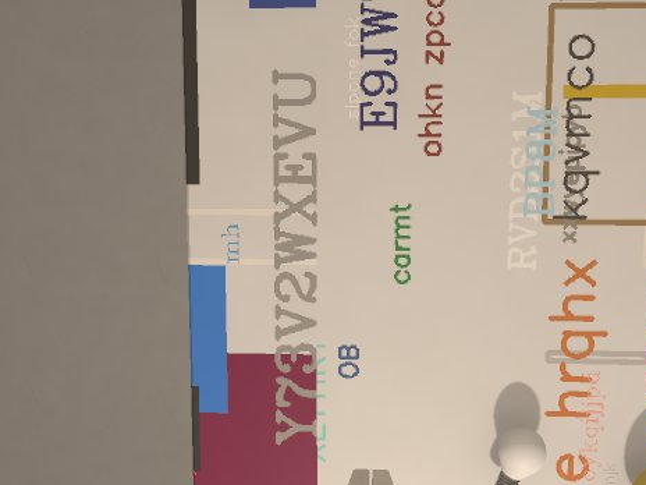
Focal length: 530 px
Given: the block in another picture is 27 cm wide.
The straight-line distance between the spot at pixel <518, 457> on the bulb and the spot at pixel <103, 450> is 117 cm.
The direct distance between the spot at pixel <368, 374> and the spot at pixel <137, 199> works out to 97 cm.
